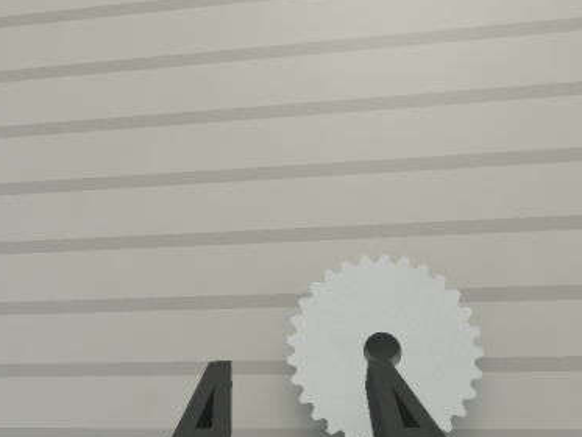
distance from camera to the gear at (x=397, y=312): 6 inches
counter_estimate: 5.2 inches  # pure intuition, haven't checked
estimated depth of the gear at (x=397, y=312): 6 inches
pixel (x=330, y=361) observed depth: 6.1 inches
